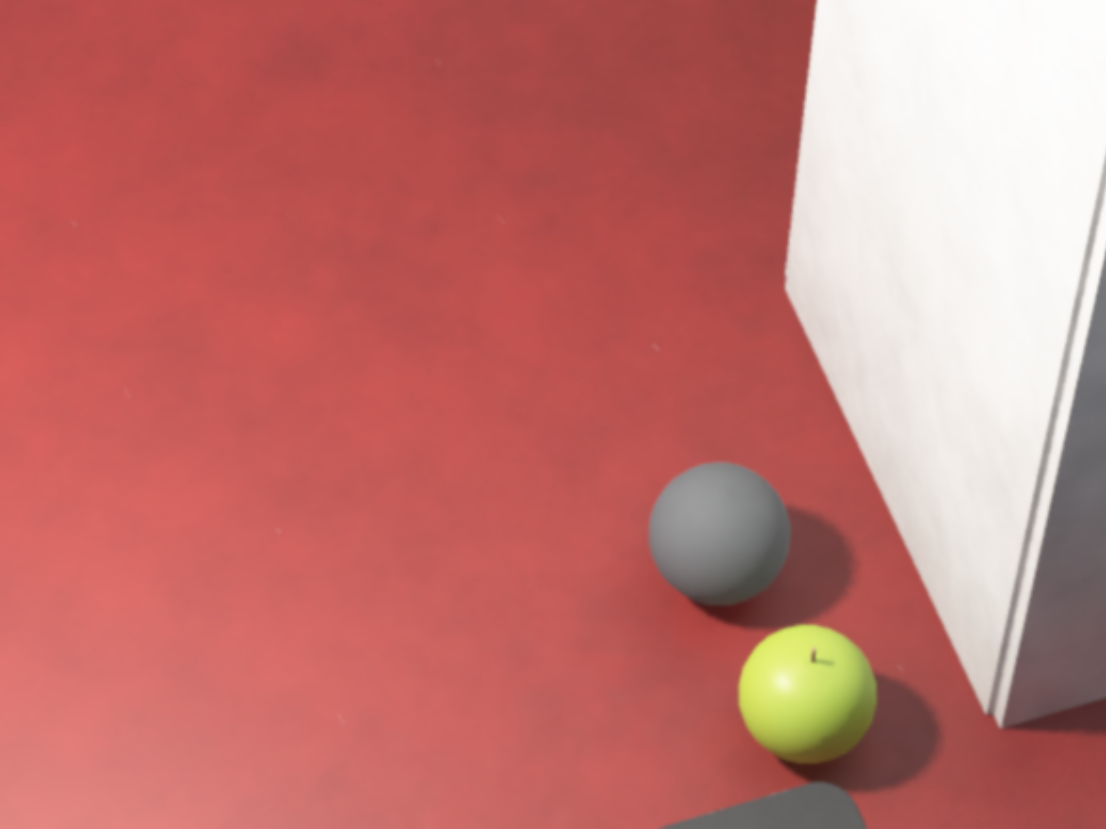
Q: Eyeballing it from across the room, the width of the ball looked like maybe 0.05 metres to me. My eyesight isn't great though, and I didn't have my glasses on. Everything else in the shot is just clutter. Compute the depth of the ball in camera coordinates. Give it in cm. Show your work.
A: Physical size ≈ 6.5 cm
Edges: (649, 533), (788, 533)
Size in the image = 788 − 649 = 139 px
Focal length ≈ 3980 px
Depth = focal length × physical size / size in the image = 3980 × 6.5 / 139 = 186.1 cm
